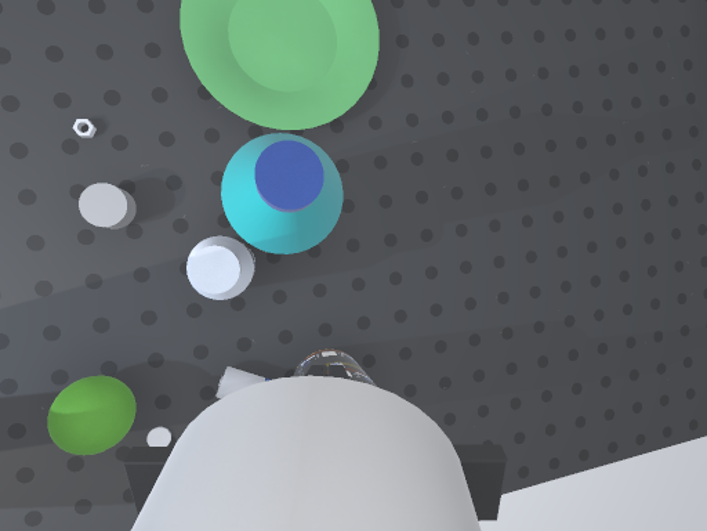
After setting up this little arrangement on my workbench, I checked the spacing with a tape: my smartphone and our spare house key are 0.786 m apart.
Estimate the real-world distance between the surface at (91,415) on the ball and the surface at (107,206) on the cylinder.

Close to 0.153 m.

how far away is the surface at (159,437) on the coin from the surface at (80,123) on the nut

That's roughly 0.264 m.

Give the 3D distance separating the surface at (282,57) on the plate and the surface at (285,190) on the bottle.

About 0.235 m, straight-line.

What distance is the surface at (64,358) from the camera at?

The surface at (64,358) sits about 0.334 m away.

